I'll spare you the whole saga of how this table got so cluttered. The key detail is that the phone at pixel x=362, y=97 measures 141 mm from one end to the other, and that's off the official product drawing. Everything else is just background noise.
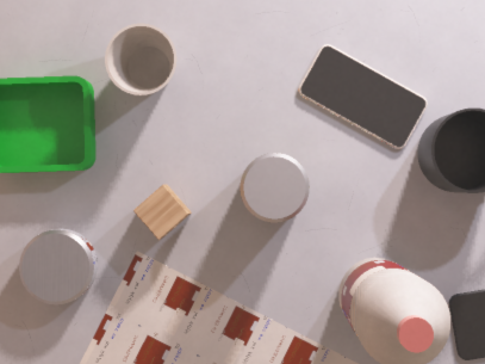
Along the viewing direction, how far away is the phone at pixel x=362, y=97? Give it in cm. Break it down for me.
Real size ≈ 14.1 cm (from the question)
Edge pixels: (309, 67), (416, 126)
Size in pixels = √((416 - 309)² + (126 - 67)²) = 122 px
Focal length ≈ 1010 px
Distance from the camera = focal length · real size / size in pixels = 1010 · 14.1 / 122 = 116.7 cm
